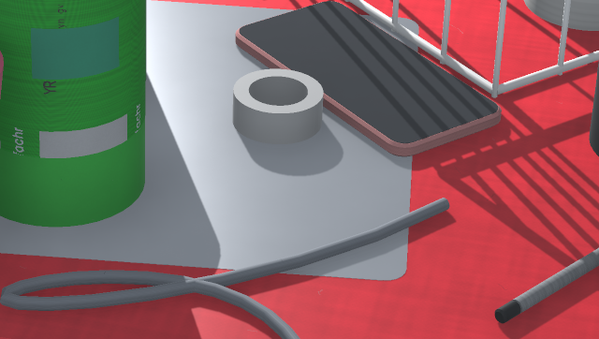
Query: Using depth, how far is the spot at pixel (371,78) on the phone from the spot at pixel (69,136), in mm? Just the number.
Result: 216
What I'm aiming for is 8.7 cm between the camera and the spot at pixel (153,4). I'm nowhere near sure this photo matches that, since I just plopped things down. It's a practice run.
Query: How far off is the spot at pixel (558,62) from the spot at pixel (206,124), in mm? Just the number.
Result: 209
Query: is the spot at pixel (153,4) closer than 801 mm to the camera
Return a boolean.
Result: False
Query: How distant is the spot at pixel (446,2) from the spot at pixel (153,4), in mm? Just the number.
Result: 183
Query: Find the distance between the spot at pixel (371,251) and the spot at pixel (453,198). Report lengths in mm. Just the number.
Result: 67
